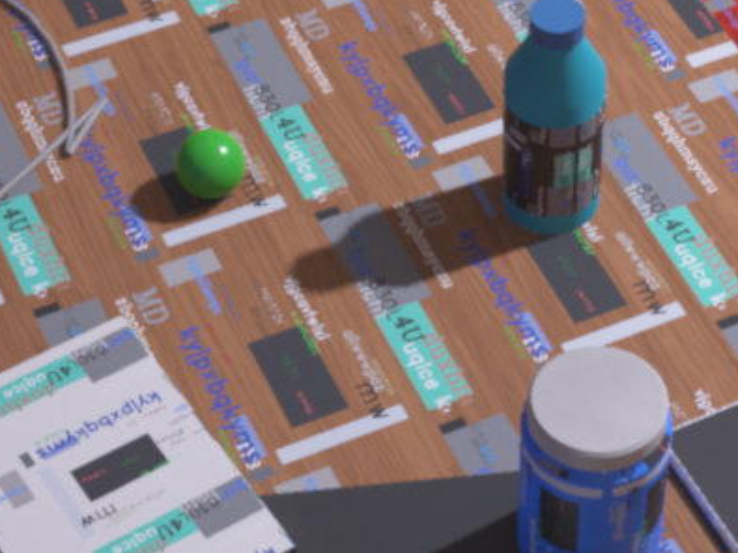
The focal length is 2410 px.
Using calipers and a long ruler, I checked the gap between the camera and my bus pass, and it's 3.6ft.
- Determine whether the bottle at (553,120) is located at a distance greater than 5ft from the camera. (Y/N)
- N
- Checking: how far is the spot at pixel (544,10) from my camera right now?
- ~4.2ft
